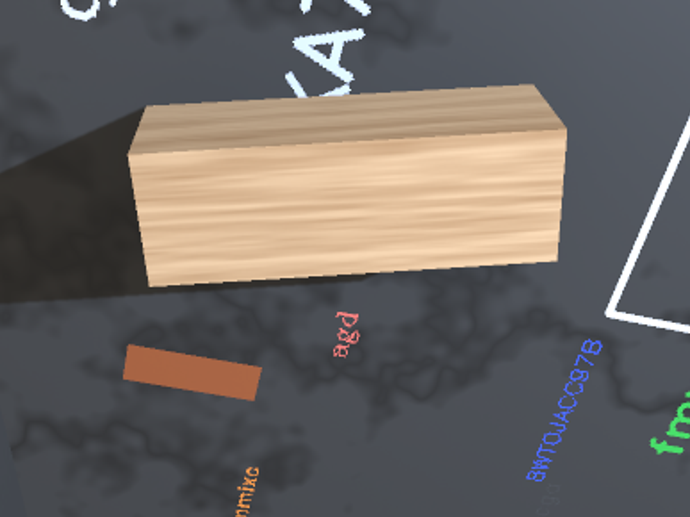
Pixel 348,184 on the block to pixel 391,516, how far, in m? Looks like 0.098 m.
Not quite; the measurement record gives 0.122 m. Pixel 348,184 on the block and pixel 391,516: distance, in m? The answer is 0.122 m.
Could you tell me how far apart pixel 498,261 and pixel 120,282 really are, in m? Straight line: 0.095 m.
